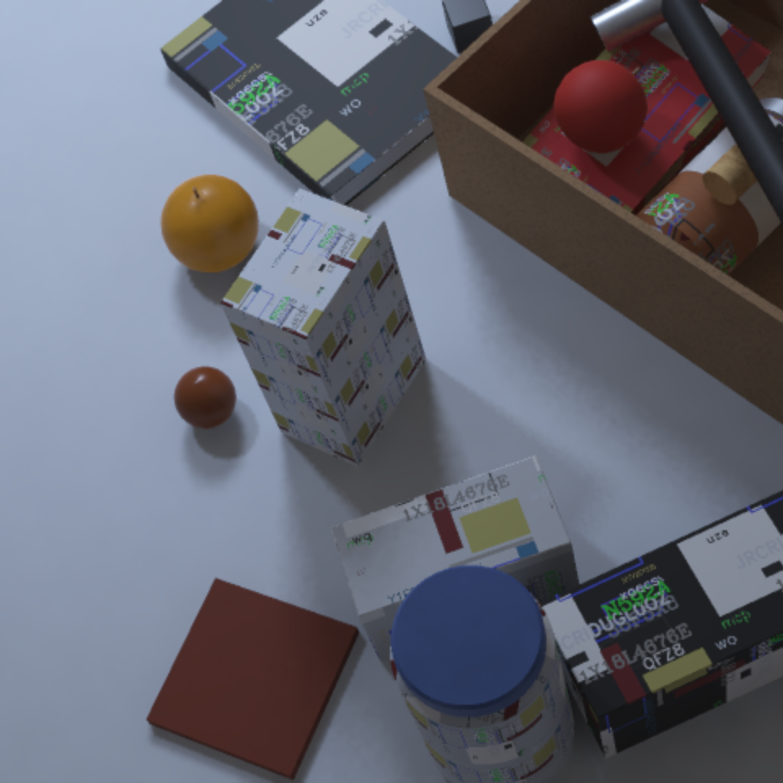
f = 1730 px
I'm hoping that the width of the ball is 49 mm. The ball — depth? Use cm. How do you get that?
Physical span ≈ 4.1 cm
Edge pixels: (175, 398), (235, 398)
Apparent span = 235 - 175 = 60 px
Distance = focal length · physical span / apparent span = 1730 · 4.1 / 60 = 118.2 cm
